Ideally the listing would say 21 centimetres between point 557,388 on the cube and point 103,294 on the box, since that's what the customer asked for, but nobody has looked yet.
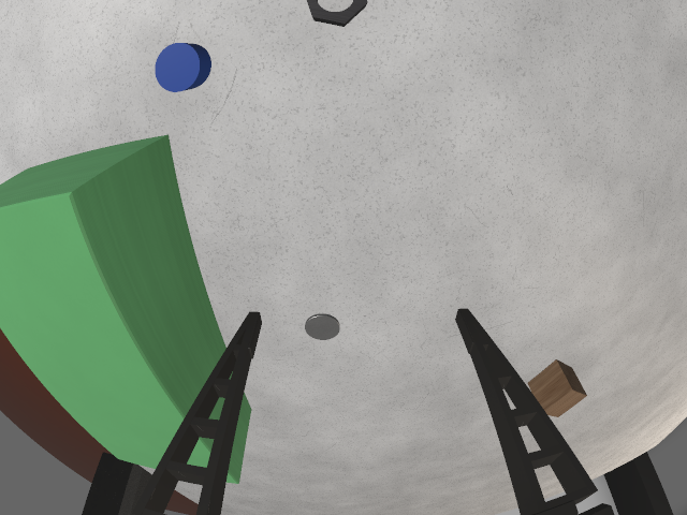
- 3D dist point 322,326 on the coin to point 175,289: 8 centimetres
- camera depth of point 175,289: 13 centimetres
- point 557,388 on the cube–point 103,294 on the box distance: 27 centimetres
